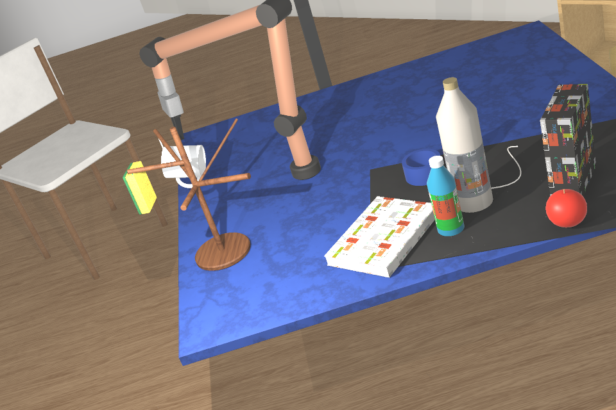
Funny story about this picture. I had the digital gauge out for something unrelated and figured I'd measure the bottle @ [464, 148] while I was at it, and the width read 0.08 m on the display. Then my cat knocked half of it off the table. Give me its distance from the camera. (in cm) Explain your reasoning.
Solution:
Real span = 8.0 cm (given)
Edge pixels: (443, 148), (482, 141)
Span in the image = sqrt((482 - 443)**2 + (148 - 141)**2) = 40 px
Focal length ~ 800 px
Distance from the camera = focal length * real span / span in the image = 800 * 8.0 / 40 = 160.0 cm
